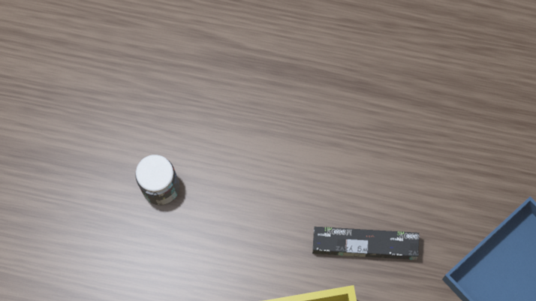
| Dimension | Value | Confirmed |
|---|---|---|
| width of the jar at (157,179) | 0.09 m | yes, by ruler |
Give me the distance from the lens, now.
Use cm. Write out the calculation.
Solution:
Physical size = 9.0 cm (from the question)
Edges: (140, 188), (174, 171)
Size in the image = √((174 - 140)² + (188 - 171)²) = 38 px
Focal length ≈ 1340 px
Distance from the camera = focal length · physical size / size in the image = 1340 · 9.0 / 38 = 317.4 cm
